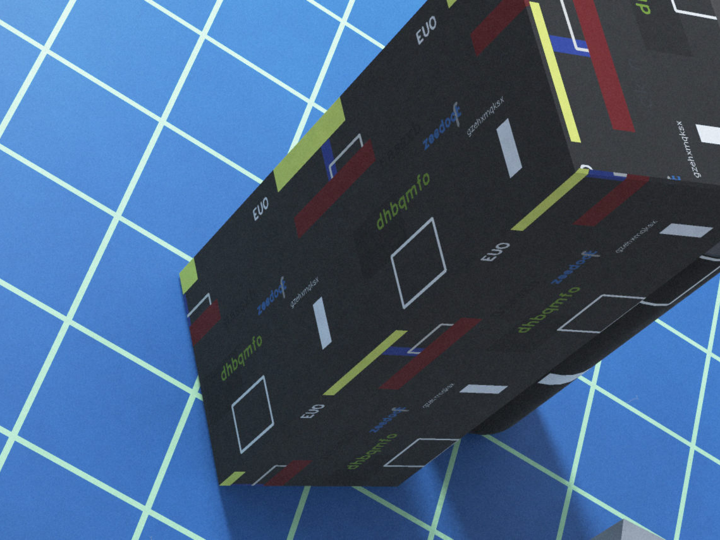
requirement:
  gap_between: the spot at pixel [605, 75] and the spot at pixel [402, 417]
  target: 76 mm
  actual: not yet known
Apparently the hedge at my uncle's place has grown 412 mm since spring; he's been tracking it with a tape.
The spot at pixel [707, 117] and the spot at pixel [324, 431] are 152 mm apart.
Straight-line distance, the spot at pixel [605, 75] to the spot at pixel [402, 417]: 140 mm.
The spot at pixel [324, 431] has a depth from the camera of 553 mm.
